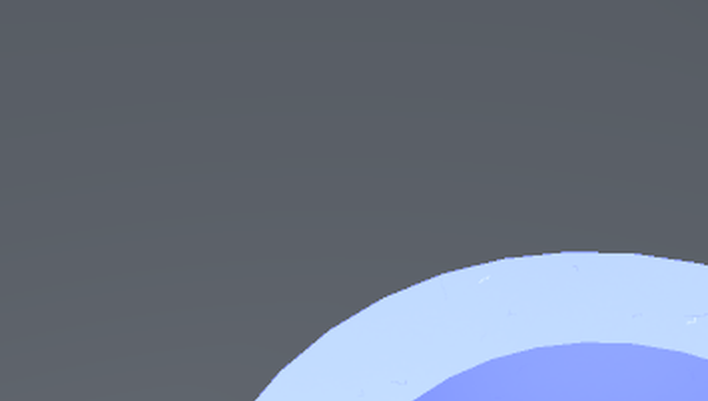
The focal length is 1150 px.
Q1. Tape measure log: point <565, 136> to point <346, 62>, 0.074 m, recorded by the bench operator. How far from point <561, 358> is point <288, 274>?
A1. 0.111 m

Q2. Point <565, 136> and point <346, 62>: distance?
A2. Straight line: 0.074 m.

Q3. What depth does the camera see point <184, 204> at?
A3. Depth: 0.326 m.

